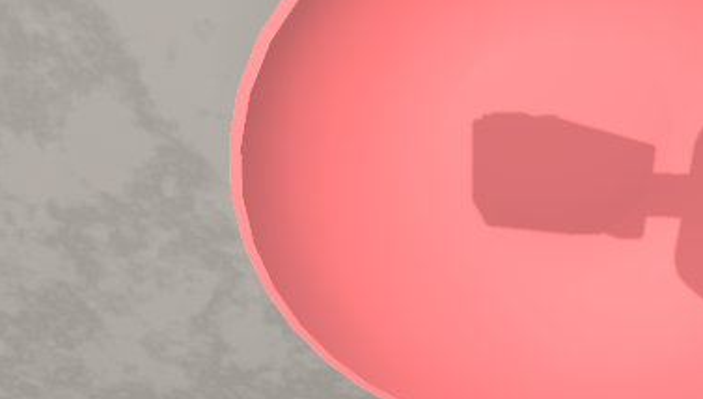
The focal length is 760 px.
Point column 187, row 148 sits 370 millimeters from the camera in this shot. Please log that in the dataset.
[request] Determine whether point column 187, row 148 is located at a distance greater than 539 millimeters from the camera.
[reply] No.
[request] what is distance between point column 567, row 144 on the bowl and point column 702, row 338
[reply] 113 millimeters.
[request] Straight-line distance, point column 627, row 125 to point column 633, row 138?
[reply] 7 millimeters.
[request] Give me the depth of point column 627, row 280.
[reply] 354 millimeters.
